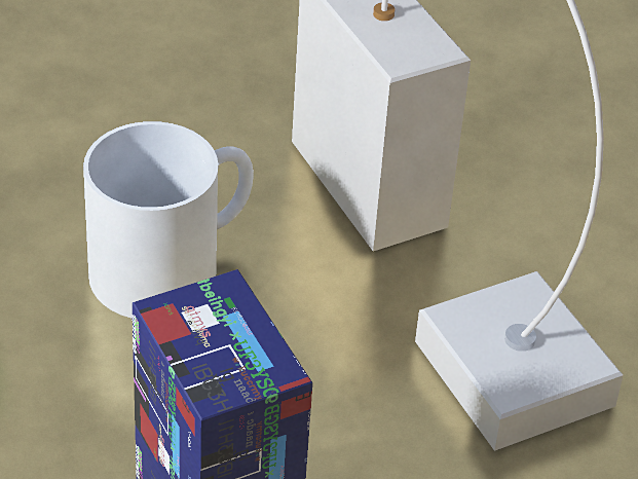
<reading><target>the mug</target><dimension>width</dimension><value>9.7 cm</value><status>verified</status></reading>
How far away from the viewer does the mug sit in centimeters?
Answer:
114.3
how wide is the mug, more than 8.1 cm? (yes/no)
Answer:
yes
